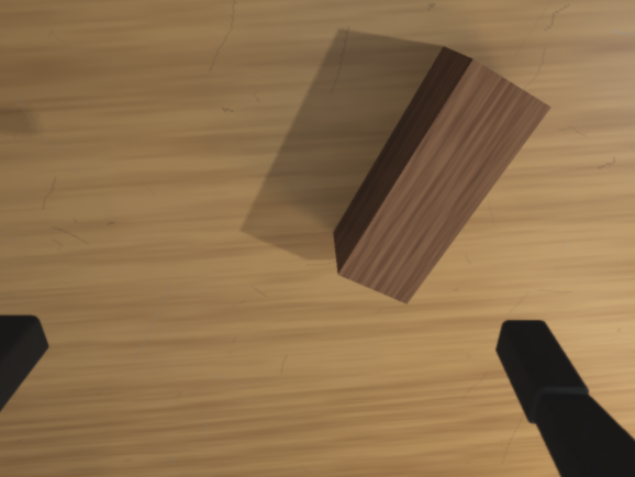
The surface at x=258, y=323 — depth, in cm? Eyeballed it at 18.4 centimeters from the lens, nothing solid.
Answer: 24.7
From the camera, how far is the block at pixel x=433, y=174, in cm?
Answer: 17
